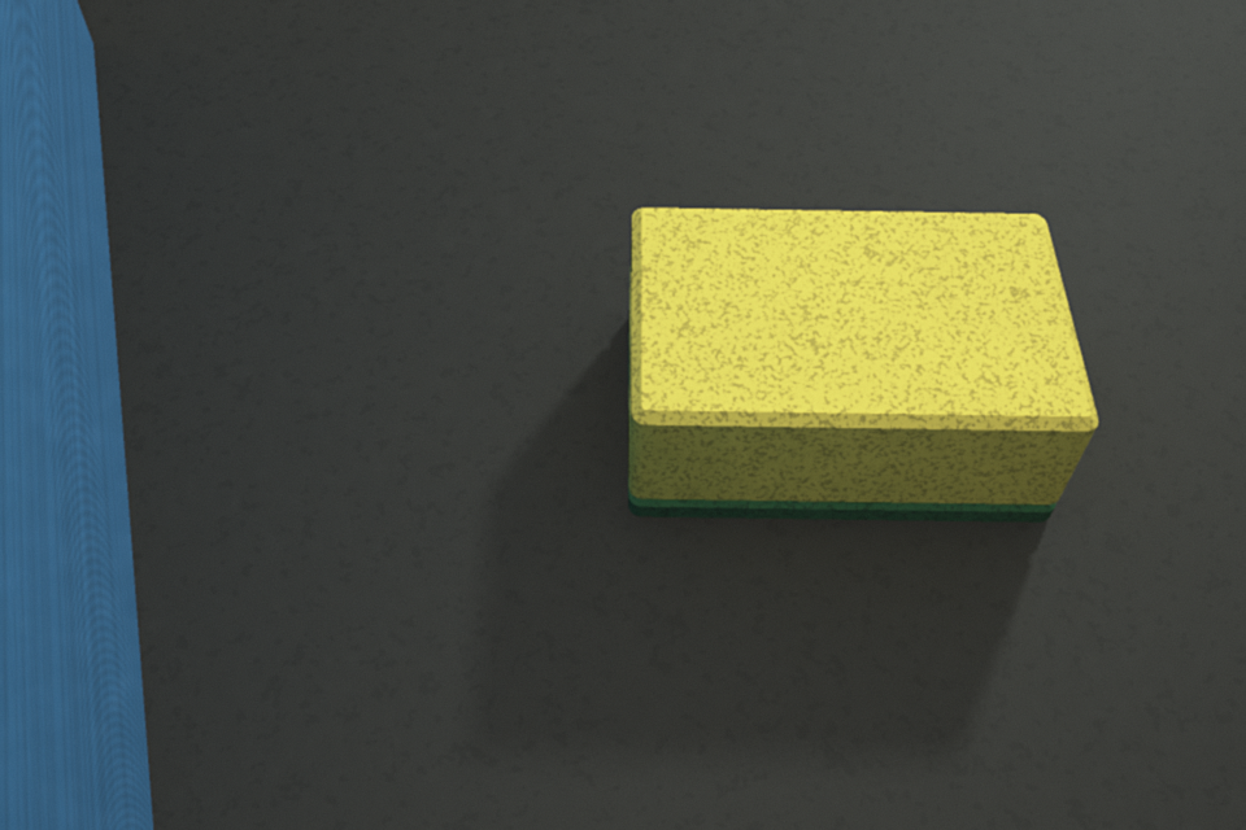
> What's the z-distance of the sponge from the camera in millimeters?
About 254 mm
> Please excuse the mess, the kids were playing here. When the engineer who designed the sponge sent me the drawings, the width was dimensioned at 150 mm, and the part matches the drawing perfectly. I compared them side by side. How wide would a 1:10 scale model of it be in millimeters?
15 mm
